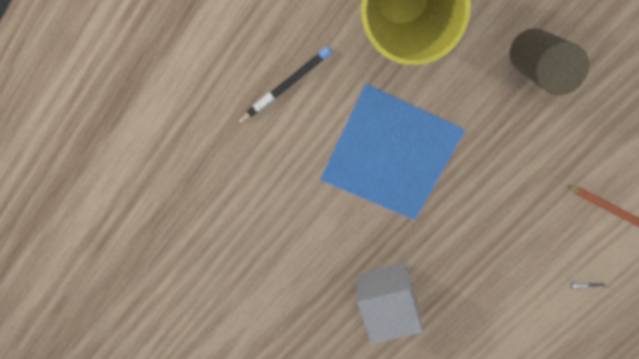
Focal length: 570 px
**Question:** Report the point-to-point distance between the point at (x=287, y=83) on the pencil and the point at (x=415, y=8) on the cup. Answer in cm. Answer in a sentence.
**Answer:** The straight-line distance between the point at (x=287, y=83) on the pencil and the point at (x=415, y=8) on the cup is 12.1 cm.

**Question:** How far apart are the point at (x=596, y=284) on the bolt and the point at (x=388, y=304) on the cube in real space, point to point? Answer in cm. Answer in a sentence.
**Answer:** Between the point at (x=596, y=284) on the bolt and the point at (x=388, y=304) on the cube, the distance is 21.3 cm.

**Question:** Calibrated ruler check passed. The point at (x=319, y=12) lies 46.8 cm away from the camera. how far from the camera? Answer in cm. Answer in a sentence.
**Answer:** The distance between the lens and the point at (x=319, y=12) is 46.8 cm.

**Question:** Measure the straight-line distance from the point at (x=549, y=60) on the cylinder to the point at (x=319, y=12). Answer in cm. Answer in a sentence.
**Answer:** Measured in 3D, the distance from the point at (x=549, y=60) on the cylinder to the point at (x=319, y=12) is 18.5 cm.

